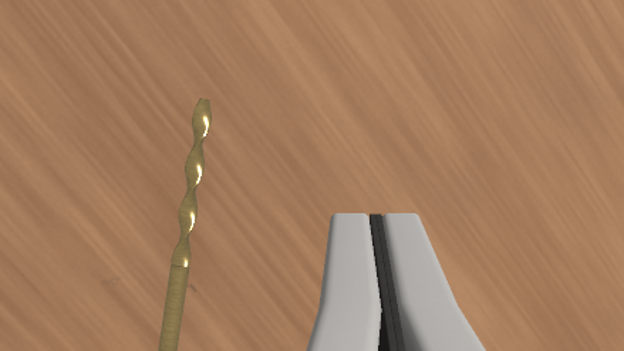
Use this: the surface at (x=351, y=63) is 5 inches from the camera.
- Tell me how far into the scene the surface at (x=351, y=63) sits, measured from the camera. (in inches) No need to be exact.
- 5 inches.
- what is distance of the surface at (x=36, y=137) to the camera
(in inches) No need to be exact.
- Around 5 inches.
